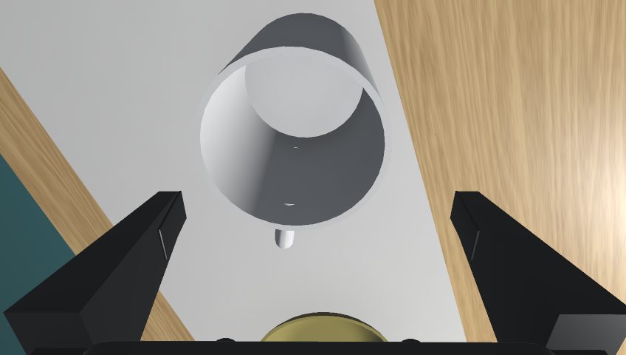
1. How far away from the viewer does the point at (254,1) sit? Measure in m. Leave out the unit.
0.241
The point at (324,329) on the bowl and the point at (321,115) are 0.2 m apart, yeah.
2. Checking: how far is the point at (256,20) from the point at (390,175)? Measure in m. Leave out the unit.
0.138
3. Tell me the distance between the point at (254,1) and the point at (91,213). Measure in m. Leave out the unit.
0.205
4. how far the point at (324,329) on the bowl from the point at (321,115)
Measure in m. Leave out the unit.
0.2
